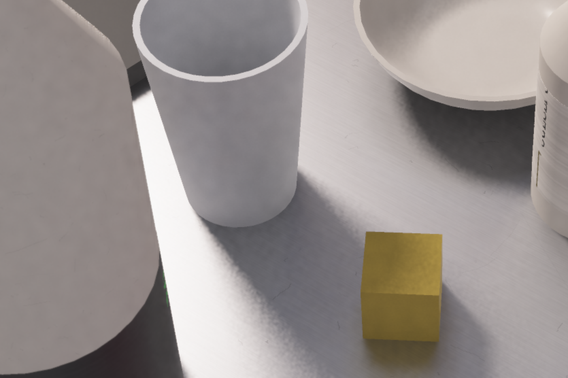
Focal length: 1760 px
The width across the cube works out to 0.03 metres.
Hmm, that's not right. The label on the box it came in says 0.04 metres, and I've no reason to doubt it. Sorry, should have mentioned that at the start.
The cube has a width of 0.04 metres.
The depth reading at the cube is 0.88 metres.
